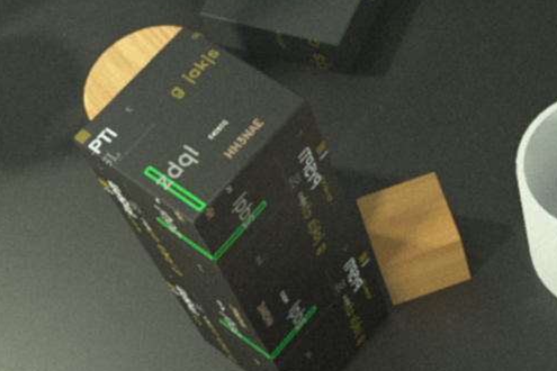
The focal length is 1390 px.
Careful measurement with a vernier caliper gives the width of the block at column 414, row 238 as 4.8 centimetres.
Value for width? 4.8 centimetres
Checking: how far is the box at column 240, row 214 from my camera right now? about 64.7 centimetres
